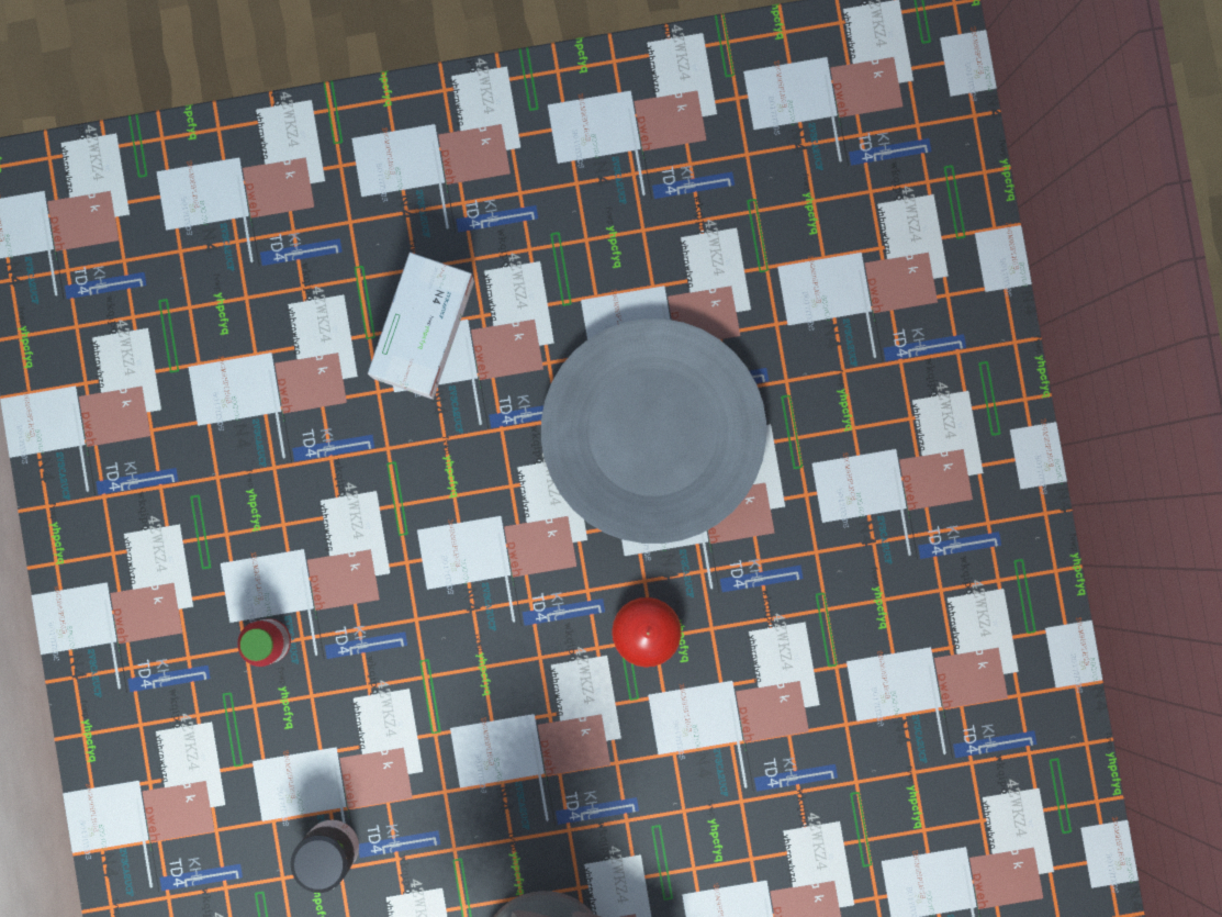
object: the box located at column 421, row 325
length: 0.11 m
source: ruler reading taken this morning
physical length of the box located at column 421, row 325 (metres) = 0.11
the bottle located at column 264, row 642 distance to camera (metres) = 1.98
